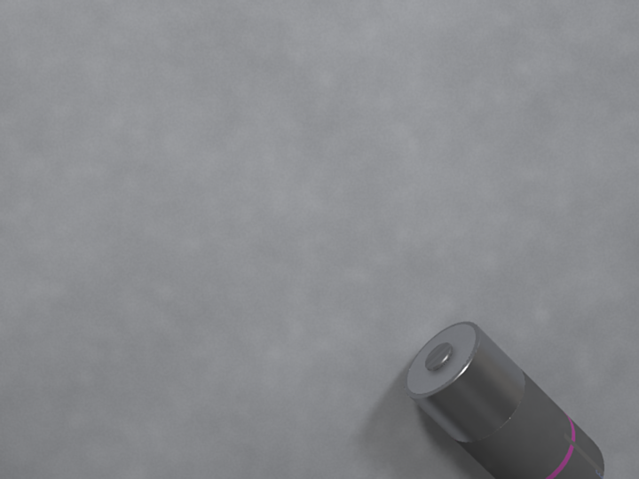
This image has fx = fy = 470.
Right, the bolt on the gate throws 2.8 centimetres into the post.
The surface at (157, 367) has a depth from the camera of 17.5 centimetres.
